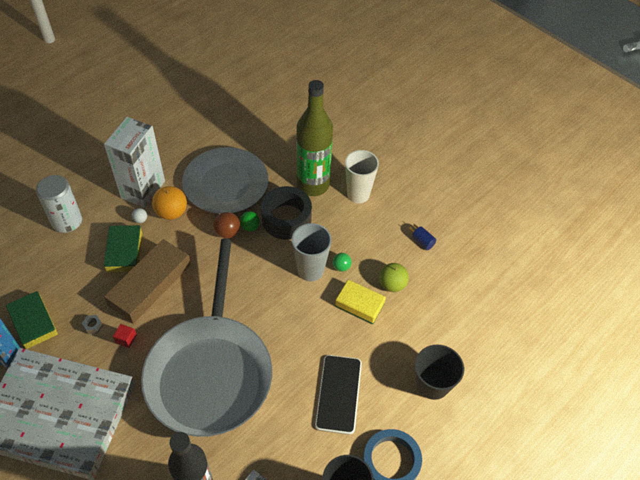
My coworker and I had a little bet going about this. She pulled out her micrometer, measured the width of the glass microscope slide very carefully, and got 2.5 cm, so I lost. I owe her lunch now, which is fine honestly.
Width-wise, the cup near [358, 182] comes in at 6 cm.
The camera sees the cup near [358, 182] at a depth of 157 cm.
